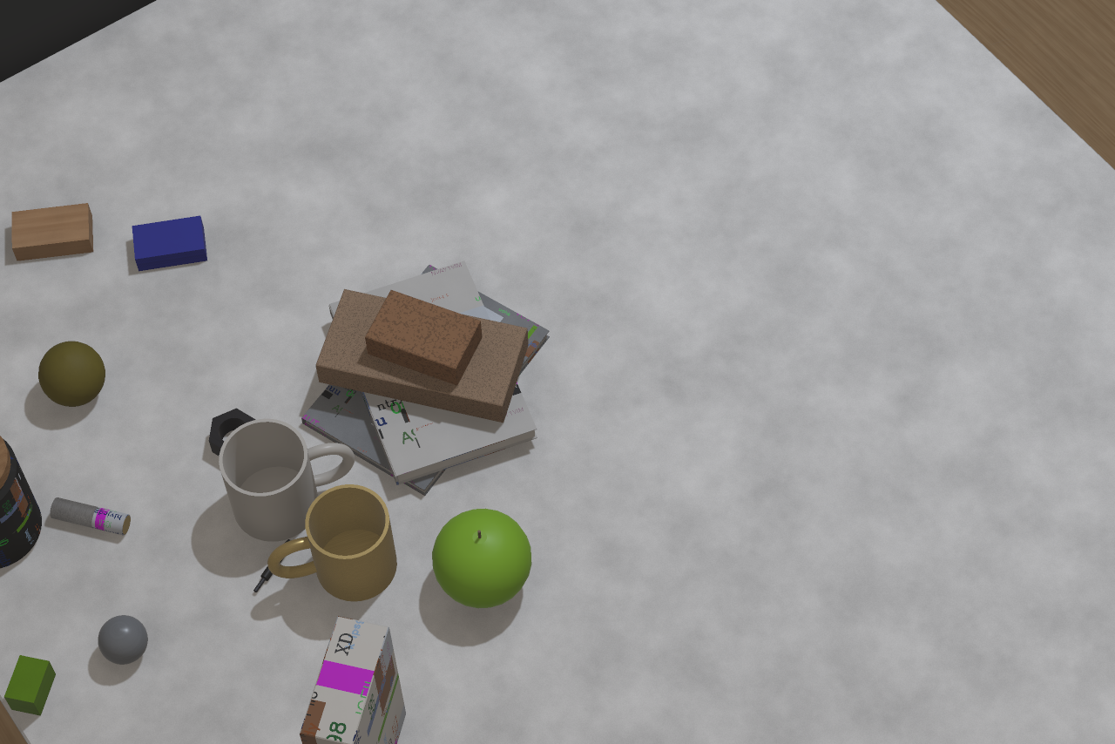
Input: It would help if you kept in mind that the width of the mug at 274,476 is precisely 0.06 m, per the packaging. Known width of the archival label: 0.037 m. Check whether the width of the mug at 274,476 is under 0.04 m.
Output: no
